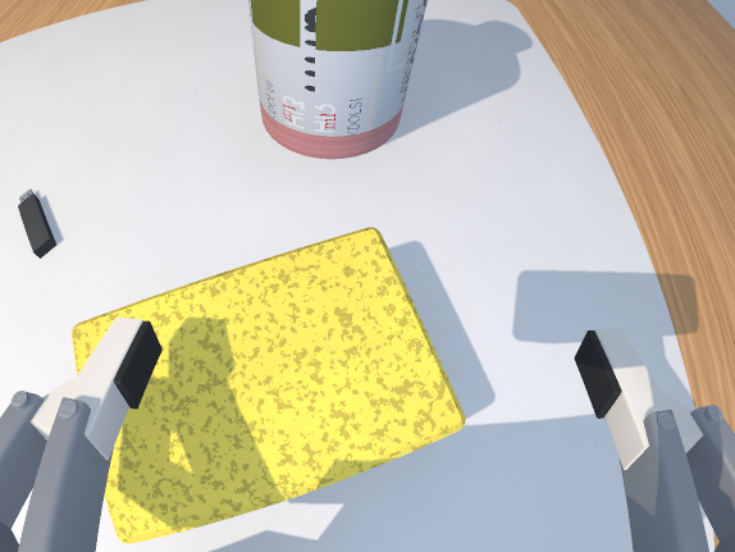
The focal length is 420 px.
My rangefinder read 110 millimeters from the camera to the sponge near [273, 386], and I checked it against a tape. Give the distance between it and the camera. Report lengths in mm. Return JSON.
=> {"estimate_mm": 110}
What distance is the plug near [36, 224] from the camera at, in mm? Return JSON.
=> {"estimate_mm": 151}
